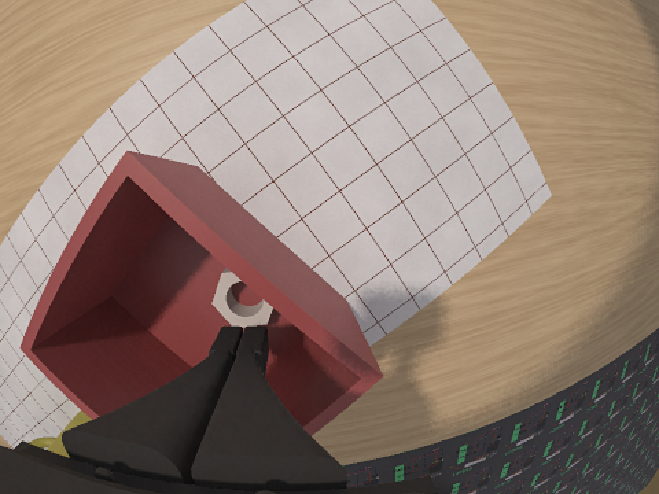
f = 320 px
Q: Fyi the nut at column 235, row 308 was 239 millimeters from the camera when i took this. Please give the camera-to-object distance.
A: 239 millimeters
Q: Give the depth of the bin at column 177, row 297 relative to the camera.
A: 246 millimeters
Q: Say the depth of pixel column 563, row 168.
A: 272 millimeters
